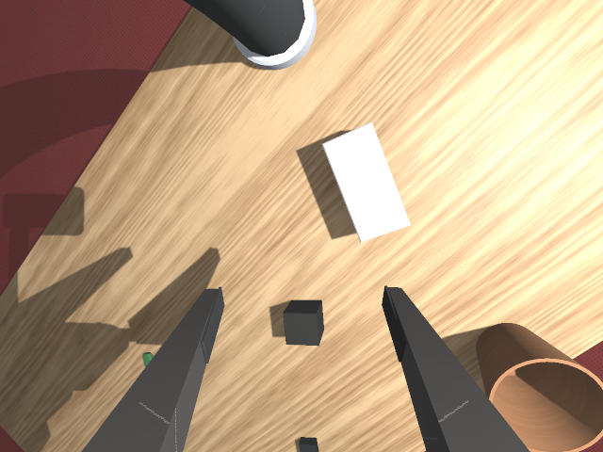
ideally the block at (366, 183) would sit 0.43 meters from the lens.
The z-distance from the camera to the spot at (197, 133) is 0.39 meters.
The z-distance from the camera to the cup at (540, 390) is 0.33 meters.
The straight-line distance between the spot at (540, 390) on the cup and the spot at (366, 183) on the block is 0.27 meters.
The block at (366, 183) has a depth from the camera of 0.3 meters.
